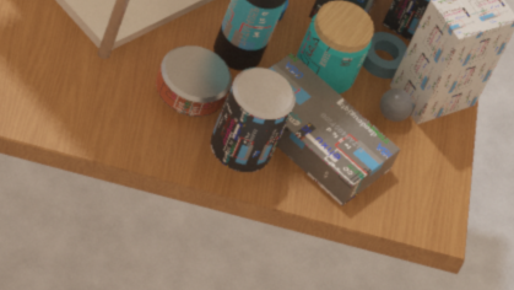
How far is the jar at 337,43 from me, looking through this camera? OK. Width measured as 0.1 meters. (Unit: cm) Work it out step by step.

Physical size ≈ 10.0 cm (as stated)
Opposite edges: (308, 31), (365, 57)
Size in pixels = sqrt((365 - 308)^2 + (57 - 31)^2) = 63 px
Focal length ≈ 2740 px
Depth = focal length * physical size / size in pixels = 2740 * 10.0 / 63 = 434.9 cm
